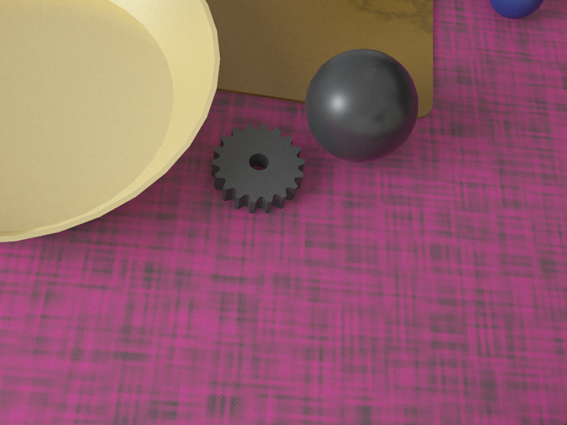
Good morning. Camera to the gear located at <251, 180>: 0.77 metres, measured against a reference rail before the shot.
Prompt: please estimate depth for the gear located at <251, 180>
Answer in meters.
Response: 0.77 metres

